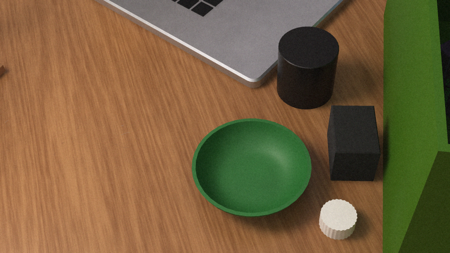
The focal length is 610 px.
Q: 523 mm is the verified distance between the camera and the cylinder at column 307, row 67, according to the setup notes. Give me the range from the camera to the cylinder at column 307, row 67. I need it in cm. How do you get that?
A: Distance ≈ 52.3 cm (given)
No estimate is needed, so the answer is 52.3 cm.
